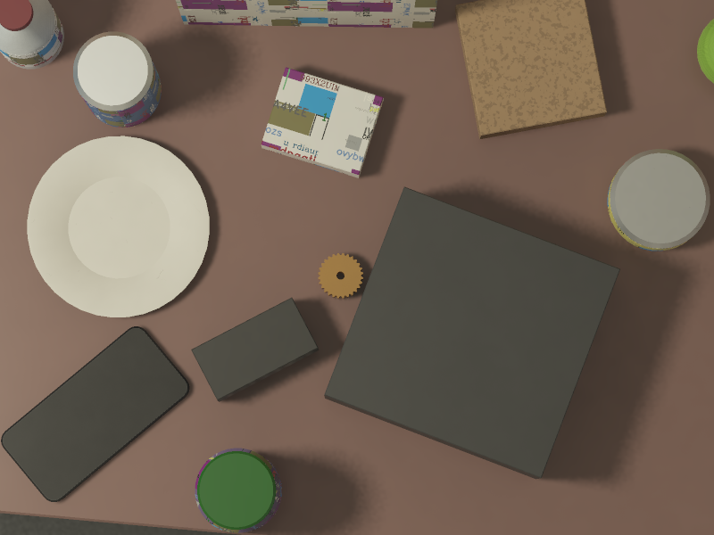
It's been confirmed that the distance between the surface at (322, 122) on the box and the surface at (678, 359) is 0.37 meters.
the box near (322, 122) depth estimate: 2.73 meters
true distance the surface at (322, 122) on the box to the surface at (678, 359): 0.37 meters
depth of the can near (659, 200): 2.72 meters
